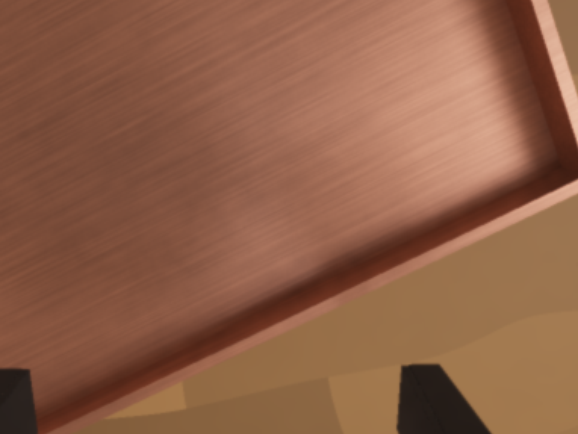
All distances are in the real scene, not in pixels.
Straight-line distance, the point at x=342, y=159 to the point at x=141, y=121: 6.7 cm.
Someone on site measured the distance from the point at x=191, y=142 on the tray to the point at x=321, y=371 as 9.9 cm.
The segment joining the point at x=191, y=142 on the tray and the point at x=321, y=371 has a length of 9.9 cm.
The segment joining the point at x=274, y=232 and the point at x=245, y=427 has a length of 8.1 cm.
